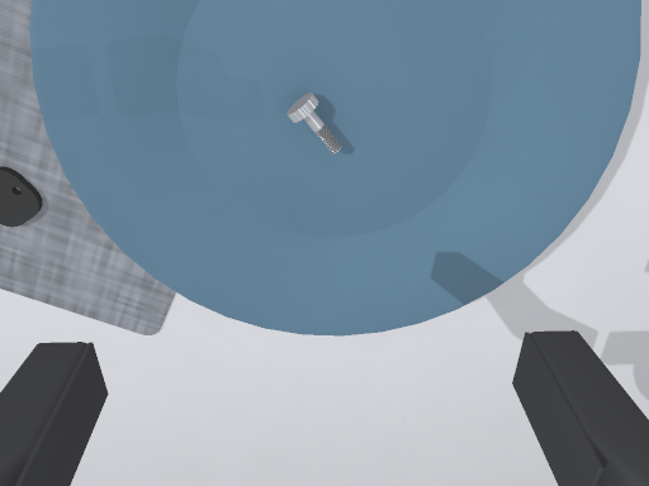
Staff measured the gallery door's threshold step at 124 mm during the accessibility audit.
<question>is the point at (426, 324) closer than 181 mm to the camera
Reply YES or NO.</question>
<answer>NO</answer>
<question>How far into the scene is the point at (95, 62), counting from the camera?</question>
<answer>Around 182 mm.</answer>
